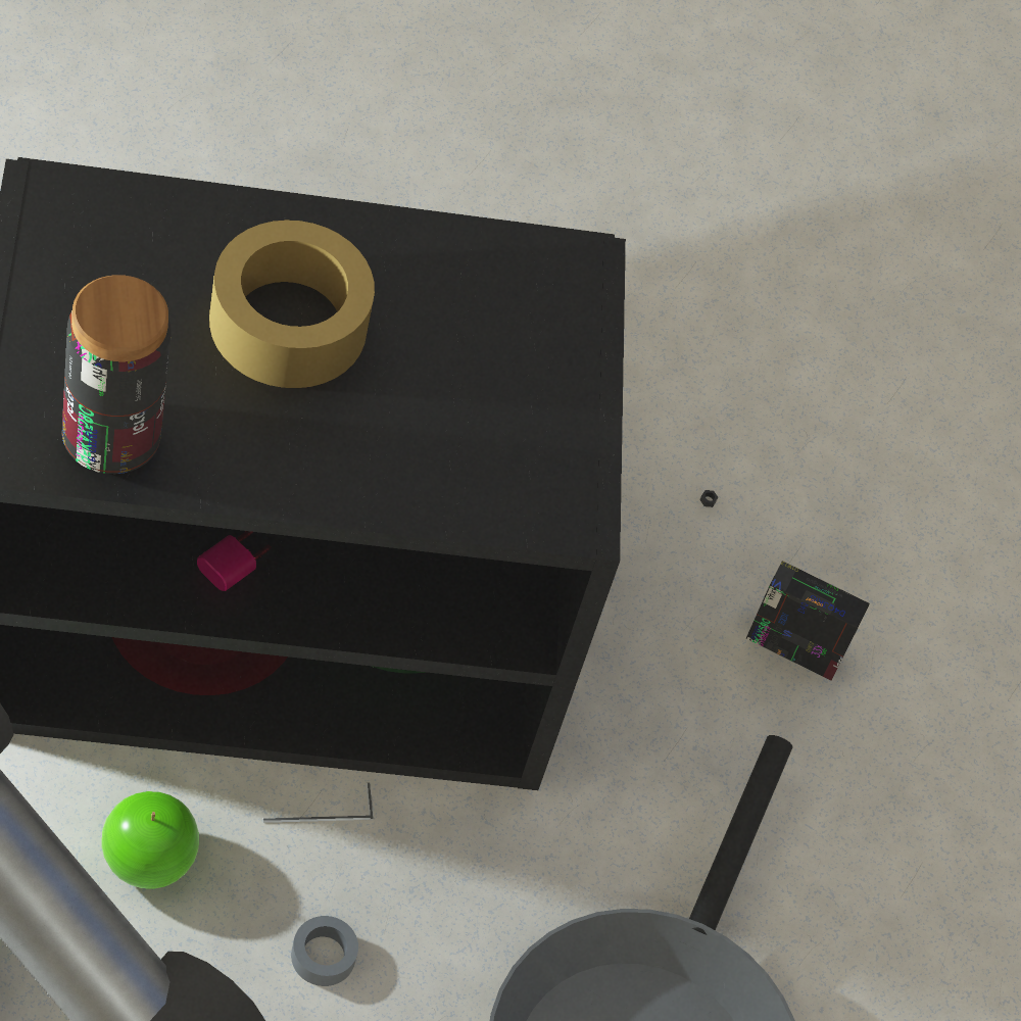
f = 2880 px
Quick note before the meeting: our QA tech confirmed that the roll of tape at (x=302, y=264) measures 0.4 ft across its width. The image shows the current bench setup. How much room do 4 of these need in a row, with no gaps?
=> That would be 1.6 ft.
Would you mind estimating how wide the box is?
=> 0.3 ft wide.
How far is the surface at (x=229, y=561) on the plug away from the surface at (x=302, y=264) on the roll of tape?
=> 0.8 ft
